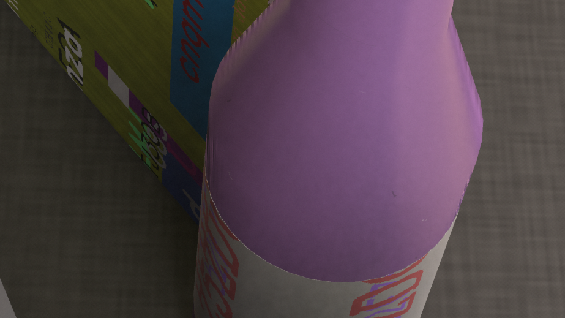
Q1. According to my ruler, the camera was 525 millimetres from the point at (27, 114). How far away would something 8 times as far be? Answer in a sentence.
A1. It works out to 4200 millimetres.

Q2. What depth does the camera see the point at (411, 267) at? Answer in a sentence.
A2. The scene depth at the point at (411, 267) is 383 millimetres.

